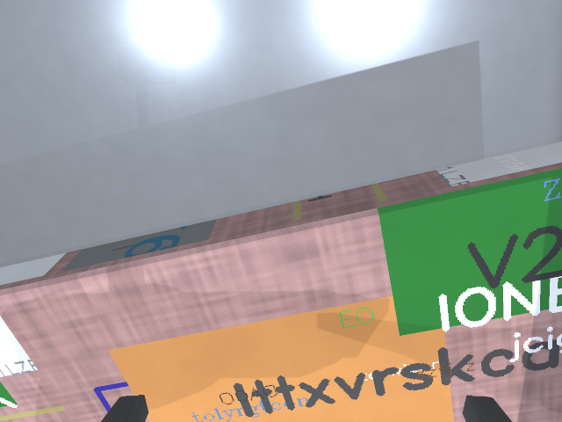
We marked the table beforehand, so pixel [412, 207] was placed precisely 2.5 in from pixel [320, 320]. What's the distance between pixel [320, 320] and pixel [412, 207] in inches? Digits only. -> 2.5
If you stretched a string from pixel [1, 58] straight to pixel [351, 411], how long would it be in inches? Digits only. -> 33.8
